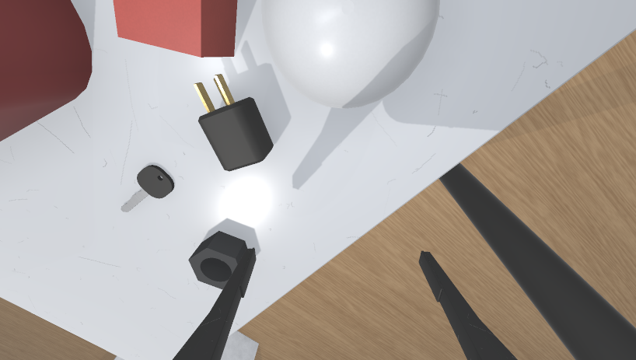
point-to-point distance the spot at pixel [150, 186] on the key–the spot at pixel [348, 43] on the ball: 7 inches.
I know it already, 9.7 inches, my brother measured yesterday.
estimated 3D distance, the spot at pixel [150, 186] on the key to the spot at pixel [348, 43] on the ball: 9.7 inches.
